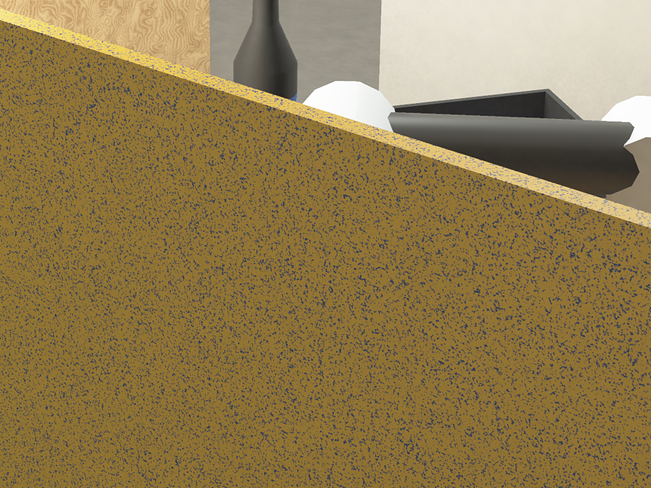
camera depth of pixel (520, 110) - 2.36 metres
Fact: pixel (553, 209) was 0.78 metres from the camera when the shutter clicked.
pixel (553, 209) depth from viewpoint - 0.78 metres
